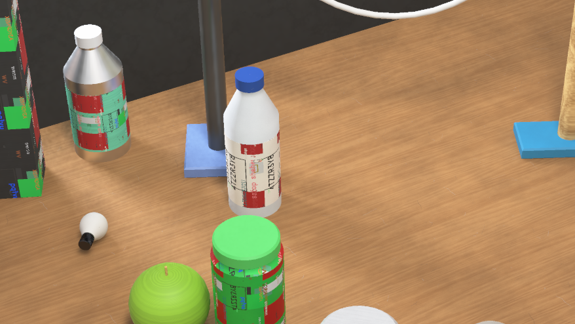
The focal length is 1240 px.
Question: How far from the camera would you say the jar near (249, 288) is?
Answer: That's 112.7cm.

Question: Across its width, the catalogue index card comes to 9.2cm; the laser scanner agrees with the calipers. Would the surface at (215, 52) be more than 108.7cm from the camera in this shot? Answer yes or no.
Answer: Yes.

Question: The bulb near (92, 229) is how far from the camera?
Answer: Looks like 131.8cm.

